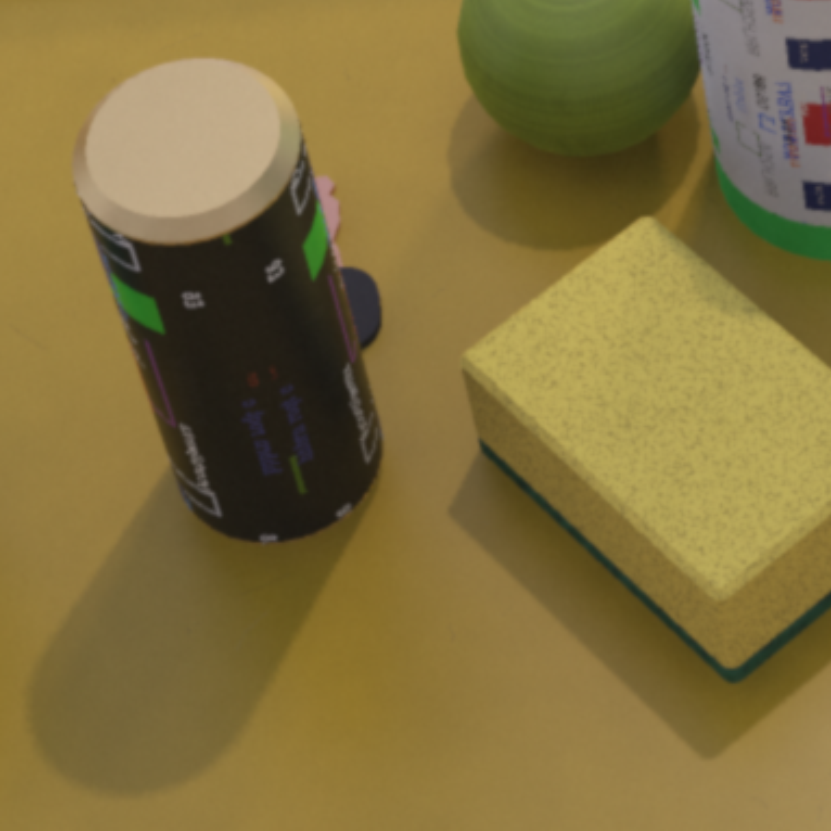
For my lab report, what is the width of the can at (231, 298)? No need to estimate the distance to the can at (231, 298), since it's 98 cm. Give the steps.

Depth ≈ 98.0 cm (from the question)
Edges: (128, 336), (338, 266)
Span in pixels = √((338 − 128)² + (336 − 266)²) = 221 px
Focal length ≈ 4080 px
True span = depth × span in pixels ÷ focal length = 98.0 × 221 ÷ 4080 = 5.3 cm
